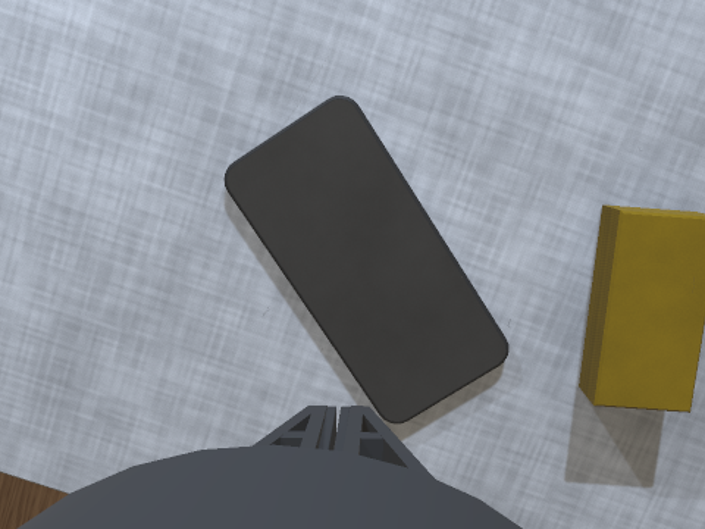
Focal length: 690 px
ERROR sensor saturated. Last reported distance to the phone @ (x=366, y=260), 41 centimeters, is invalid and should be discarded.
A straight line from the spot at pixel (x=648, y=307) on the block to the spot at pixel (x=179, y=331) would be 23.1 centimeters long.
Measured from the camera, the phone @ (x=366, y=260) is 33.9 centimeters away.
